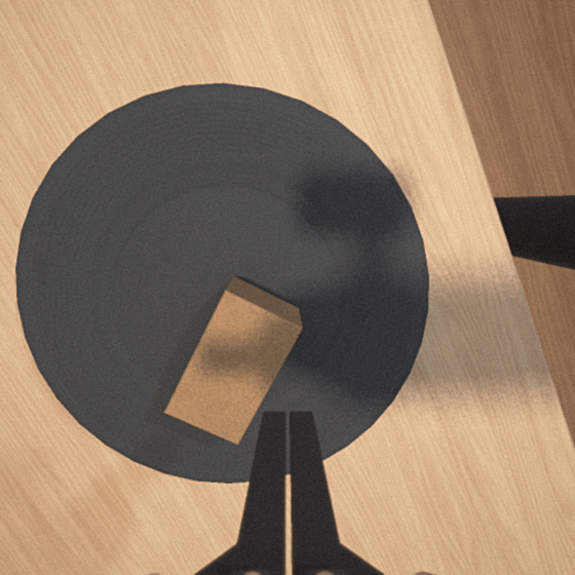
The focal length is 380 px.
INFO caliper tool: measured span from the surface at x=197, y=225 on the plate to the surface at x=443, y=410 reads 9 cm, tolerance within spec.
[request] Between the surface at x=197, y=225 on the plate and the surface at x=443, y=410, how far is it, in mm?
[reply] No need to estimate: it's 90 mm.
